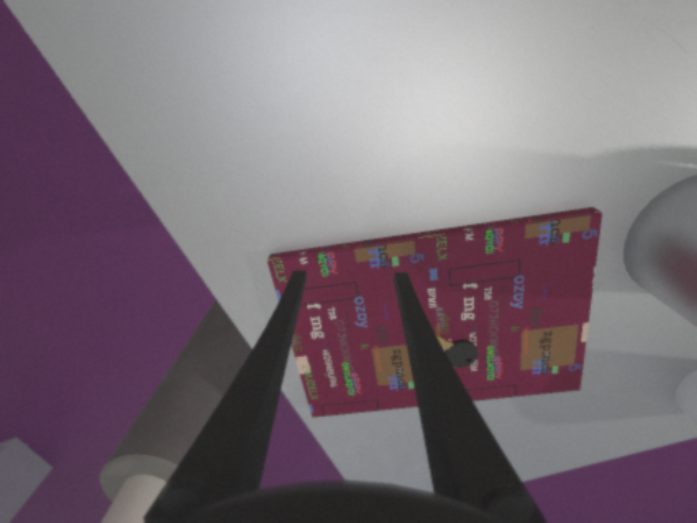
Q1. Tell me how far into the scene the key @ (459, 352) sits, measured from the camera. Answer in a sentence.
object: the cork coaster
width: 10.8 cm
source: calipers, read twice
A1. Its depth is about 26.9 cm.

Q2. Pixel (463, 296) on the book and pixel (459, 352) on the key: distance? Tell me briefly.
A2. Around 4.4 cm.

